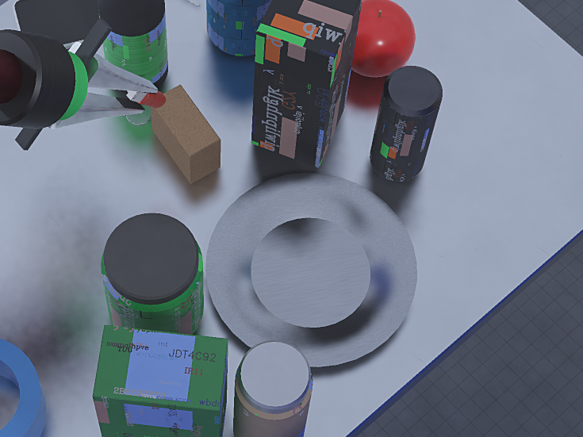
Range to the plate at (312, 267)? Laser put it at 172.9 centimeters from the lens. The depth is 172.9 centimeters.
